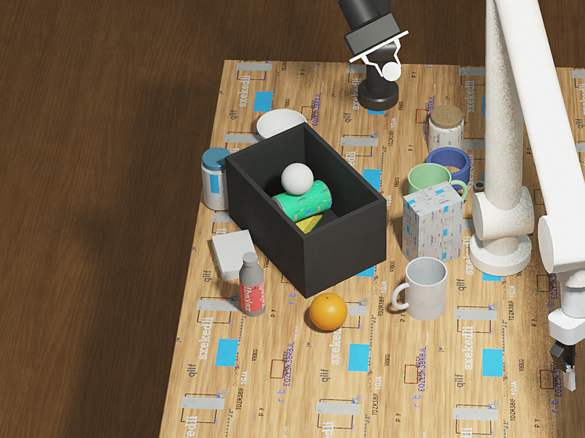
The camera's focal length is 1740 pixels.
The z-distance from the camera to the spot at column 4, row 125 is 4.9 meters.
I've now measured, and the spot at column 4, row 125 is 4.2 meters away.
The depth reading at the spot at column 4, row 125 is 4.2 meters.
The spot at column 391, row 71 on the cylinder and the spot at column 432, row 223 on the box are 0.3 meters apart.
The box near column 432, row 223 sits 3 meters from the camera.
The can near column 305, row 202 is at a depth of 3.1 meters.
